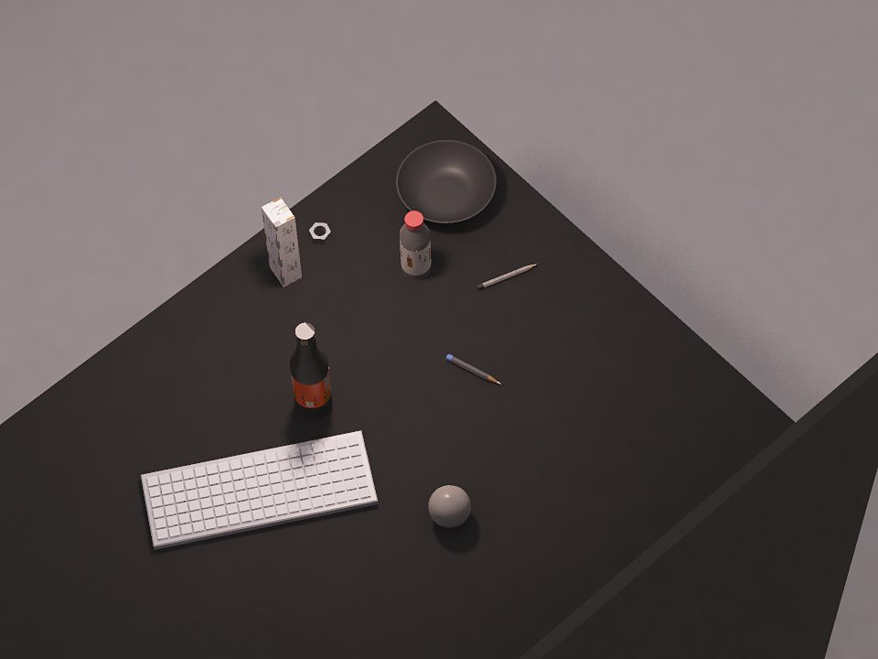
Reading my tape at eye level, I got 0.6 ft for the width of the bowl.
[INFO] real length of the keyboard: 1.3 ft
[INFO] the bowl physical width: 0.6 ft
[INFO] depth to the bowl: 15.6 ft
